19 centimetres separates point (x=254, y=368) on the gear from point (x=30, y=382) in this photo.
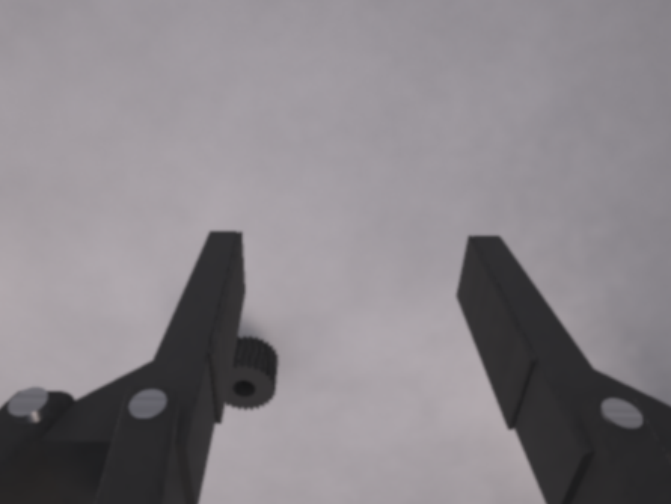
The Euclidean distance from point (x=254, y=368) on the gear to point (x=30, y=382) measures 19 centimetres.
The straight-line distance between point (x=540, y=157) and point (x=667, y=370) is 21.6 centimetres.
